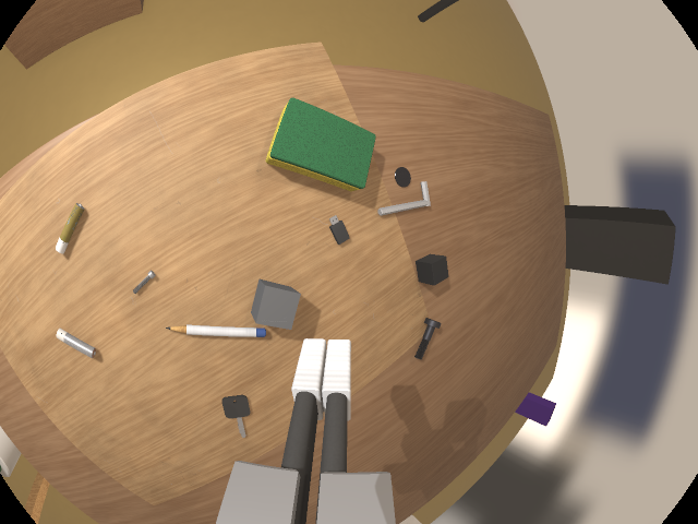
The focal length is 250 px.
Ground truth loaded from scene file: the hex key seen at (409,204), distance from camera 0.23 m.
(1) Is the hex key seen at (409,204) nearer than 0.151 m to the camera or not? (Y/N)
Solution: N
